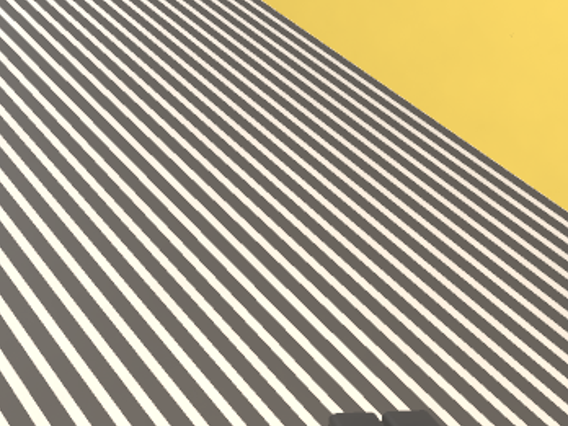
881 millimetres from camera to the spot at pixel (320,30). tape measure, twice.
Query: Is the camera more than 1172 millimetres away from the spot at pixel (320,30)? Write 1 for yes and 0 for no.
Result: 0
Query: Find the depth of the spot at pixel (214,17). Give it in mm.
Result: 743 millimetres
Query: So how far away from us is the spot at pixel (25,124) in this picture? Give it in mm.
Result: 523 millimetres
